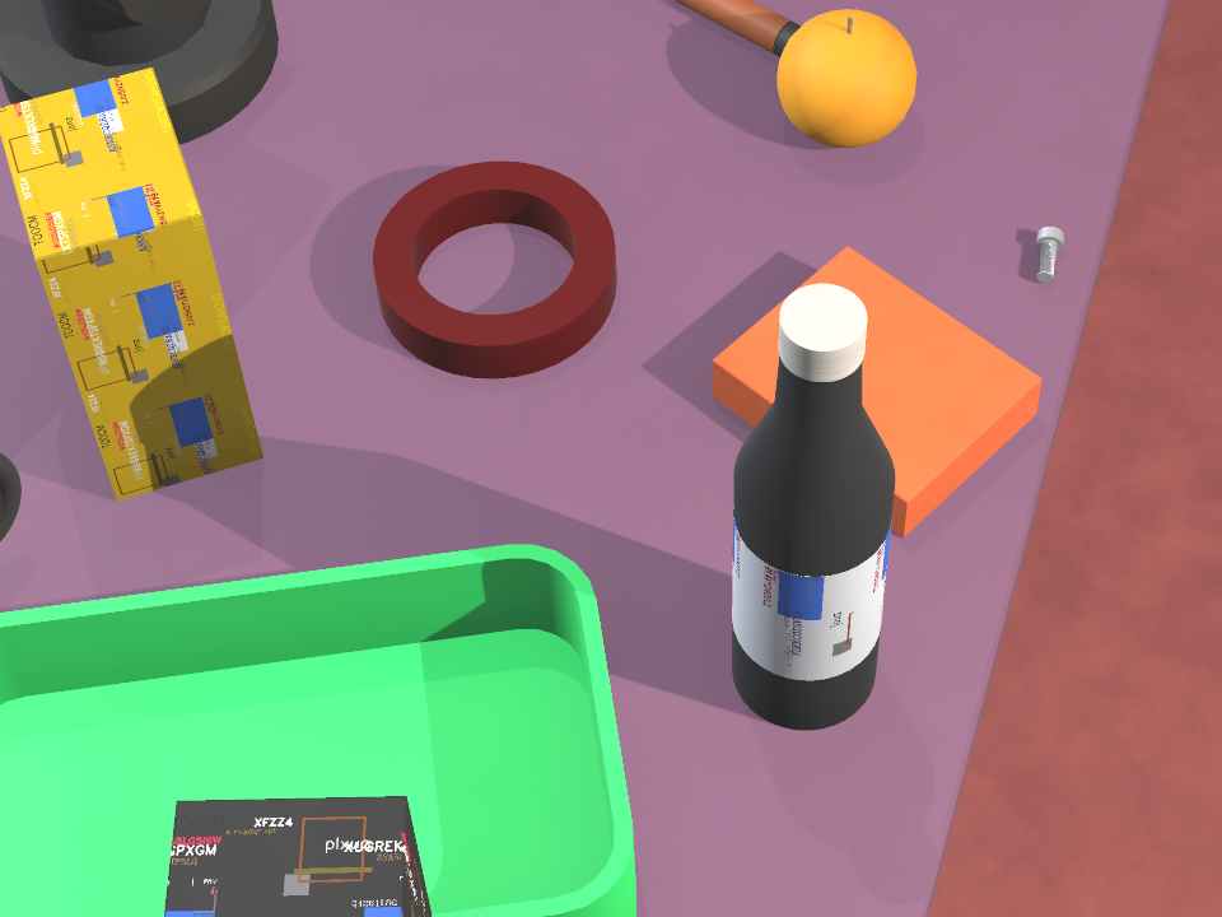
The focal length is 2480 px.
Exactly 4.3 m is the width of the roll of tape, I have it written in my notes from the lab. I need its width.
I think there's been a mix-up: it looks like 4.3 inches, not 4.3 m.
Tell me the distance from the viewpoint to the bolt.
45.2 inches
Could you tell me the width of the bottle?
2.3 inches
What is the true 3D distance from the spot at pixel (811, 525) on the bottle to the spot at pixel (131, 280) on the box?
11.6 inches
